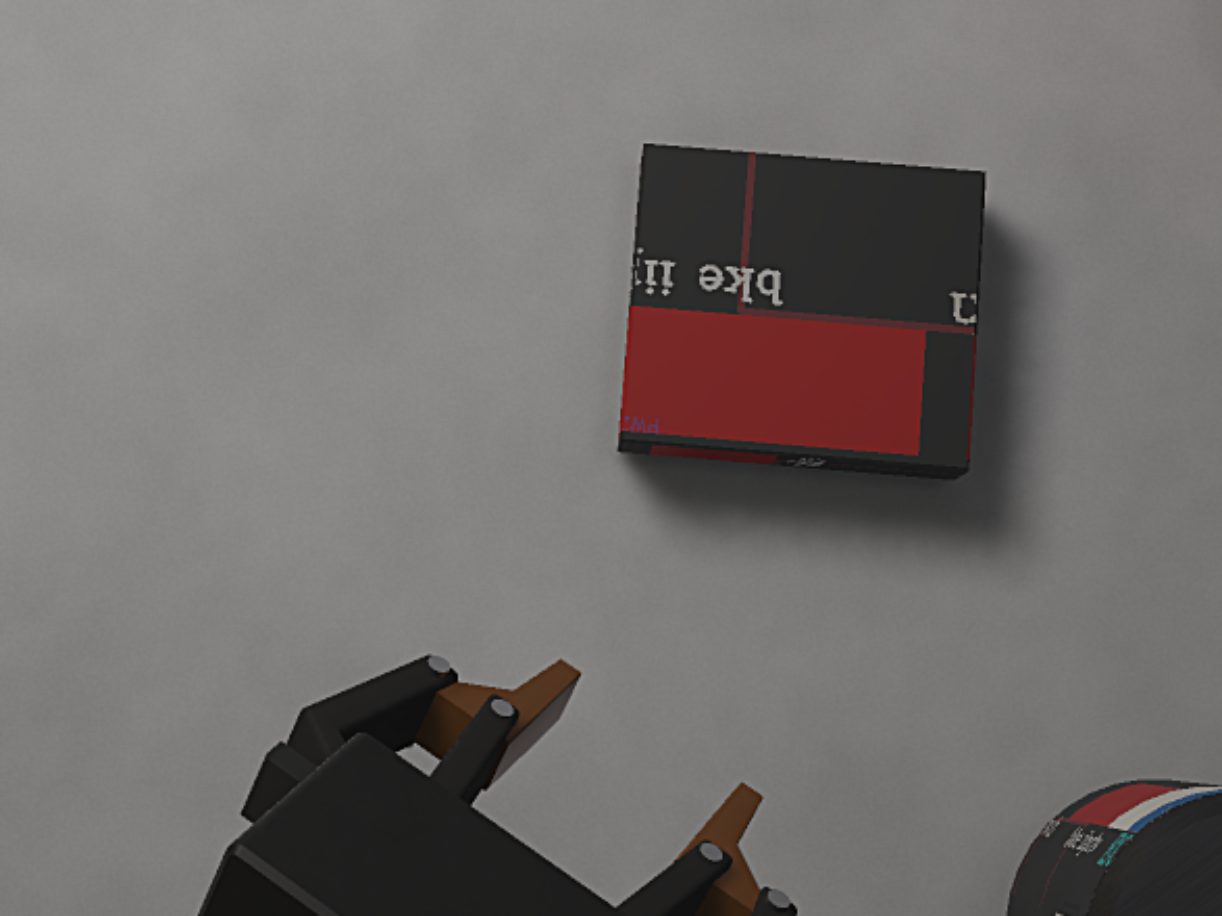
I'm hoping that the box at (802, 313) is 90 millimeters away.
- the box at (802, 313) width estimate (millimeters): 85
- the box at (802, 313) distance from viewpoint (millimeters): 701
